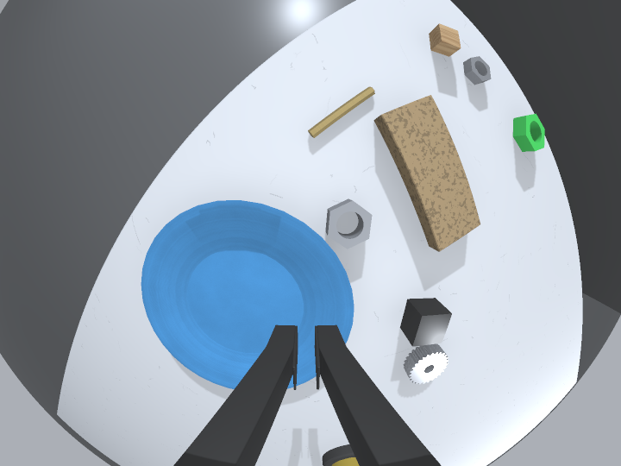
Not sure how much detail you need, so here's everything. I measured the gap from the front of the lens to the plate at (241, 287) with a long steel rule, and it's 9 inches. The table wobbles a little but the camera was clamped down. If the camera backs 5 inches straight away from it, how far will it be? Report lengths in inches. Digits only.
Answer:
14
